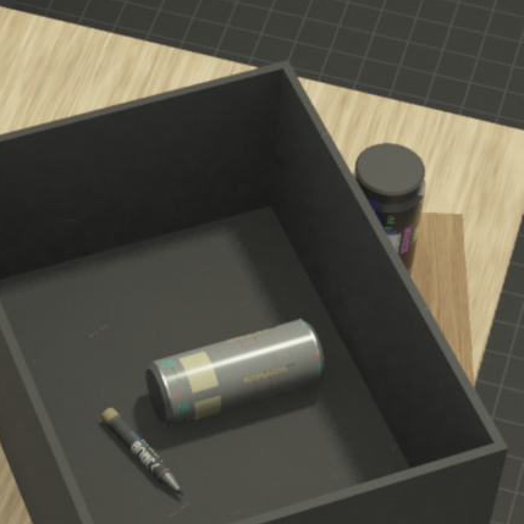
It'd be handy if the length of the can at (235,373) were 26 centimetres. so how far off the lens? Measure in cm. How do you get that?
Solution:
Physical size ≈ 13.8 cm
Edge pixels: (151, 397), (320, 348)
Size in the image = √((320 − 151)² + (397 − 348)²) = 176 px
Focal length ≈ 2320 px
Depth = focal length × physical size ÷ size in the image = 2320 × 13.8 ÷ 176 = 181.9 cm
